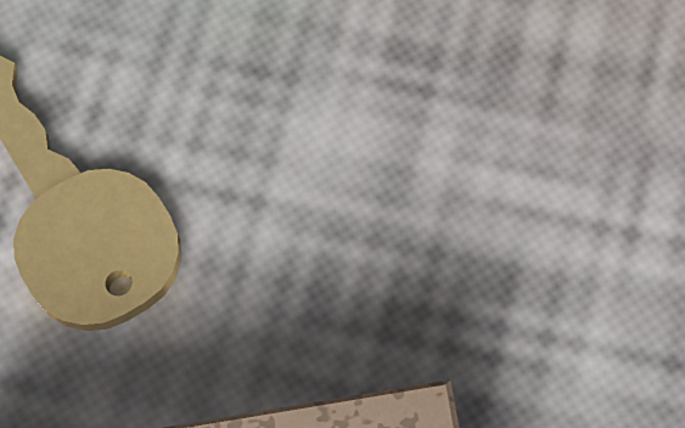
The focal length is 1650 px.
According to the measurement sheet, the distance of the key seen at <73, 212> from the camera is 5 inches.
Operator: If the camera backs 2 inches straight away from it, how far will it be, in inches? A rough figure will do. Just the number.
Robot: 7
